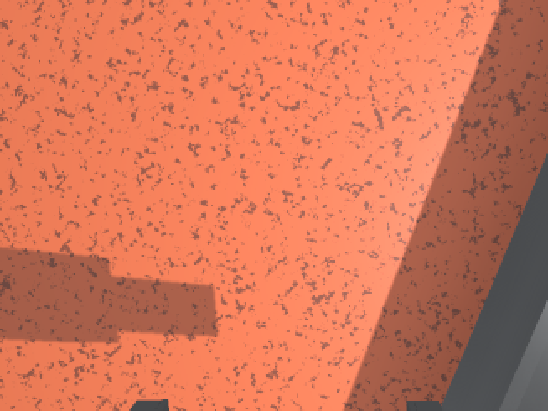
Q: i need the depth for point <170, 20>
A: 20.6 centimeters.
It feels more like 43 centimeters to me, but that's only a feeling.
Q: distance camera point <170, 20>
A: 20.6 centimeters.
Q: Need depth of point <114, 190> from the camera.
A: 21.2 centimeters.
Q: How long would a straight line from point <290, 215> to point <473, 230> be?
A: 7.5 centimeters.
